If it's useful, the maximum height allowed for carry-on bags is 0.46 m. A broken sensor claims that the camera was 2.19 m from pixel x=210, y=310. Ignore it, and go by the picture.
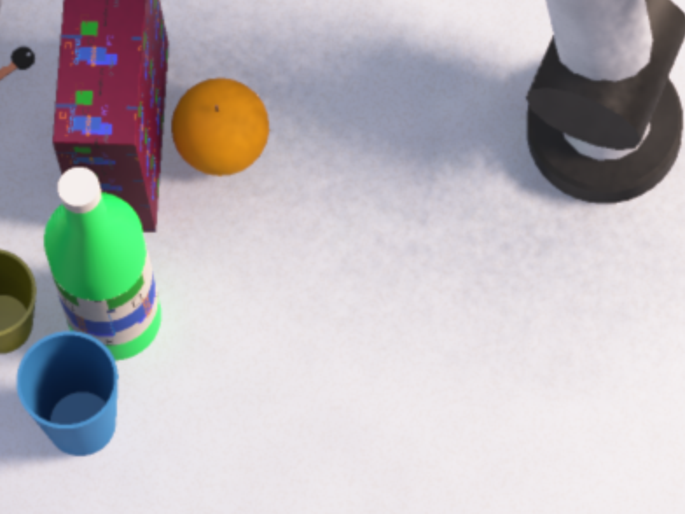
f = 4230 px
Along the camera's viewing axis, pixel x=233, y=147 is 3.4 m out.
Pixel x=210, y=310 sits 3.42 m from the camera.
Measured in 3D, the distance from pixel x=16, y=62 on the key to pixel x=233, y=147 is 0.22 m.
